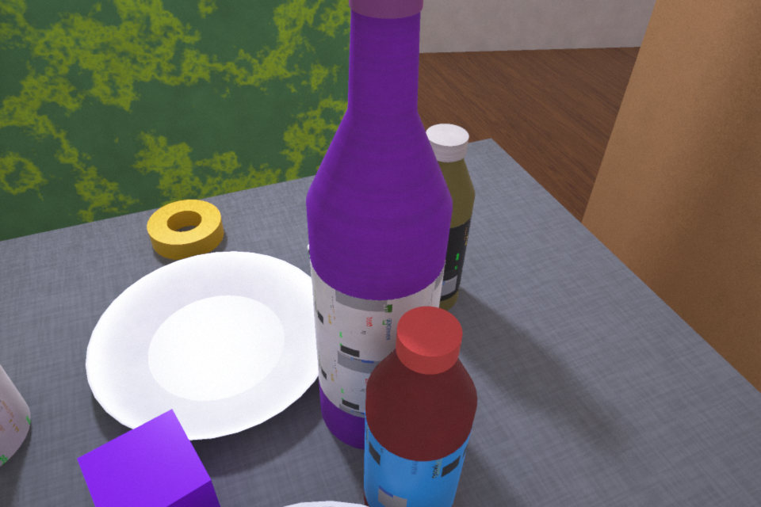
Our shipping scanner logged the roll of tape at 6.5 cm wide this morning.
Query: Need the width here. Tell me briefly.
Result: The width of the roll of tape is 6.5 cm.
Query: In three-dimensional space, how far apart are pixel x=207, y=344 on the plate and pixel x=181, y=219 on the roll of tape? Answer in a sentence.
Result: Going straight from pixel x=207, y=344 on the plate to pixel x=181, y=219 on the roll of tape covers 15.8 cm.
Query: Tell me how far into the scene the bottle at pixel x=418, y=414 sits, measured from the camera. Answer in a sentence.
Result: The camera sees the bottle at pixel x=418, y=414 at a depth of 27.1 cm.
